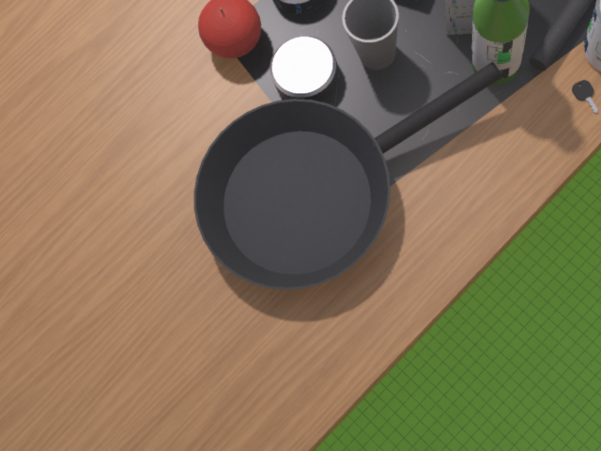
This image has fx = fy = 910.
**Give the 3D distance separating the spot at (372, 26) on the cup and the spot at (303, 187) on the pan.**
0.223 m.

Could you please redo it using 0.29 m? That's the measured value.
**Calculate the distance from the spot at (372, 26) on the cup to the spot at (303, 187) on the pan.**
0.29 m.

